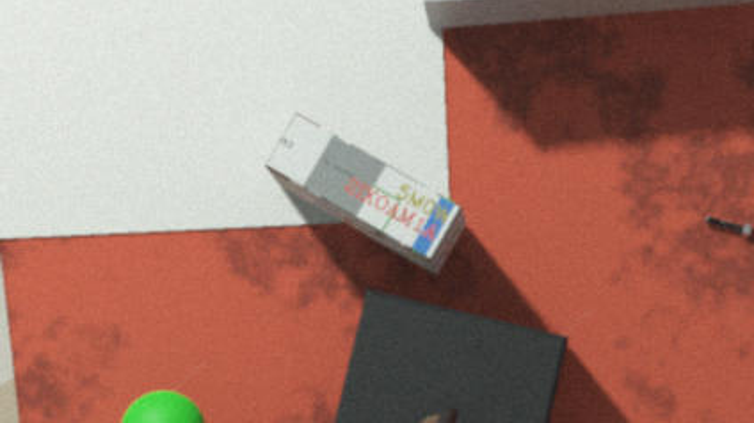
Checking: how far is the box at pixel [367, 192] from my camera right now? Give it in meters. Approximately 1.4 m
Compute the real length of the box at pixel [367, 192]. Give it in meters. Approximately 0.1 m
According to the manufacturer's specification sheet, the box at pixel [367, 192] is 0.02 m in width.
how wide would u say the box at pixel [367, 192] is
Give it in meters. 0.02 m
